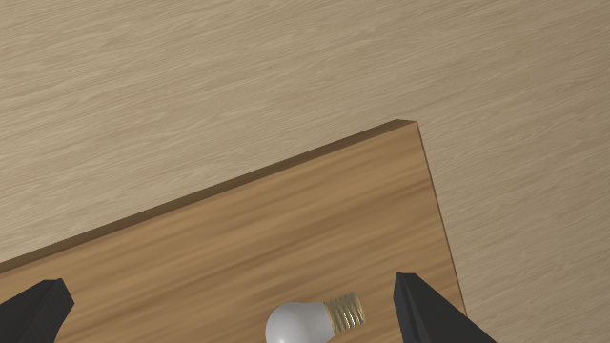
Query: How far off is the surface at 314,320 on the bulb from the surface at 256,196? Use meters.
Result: 0.065 m
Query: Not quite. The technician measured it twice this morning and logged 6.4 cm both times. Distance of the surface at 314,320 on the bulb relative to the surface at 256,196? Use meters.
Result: 0.064 m
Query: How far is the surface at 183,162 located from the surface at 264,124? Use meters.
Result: 0.233 m
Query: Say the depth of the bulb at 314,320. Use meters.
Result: 0.183 m
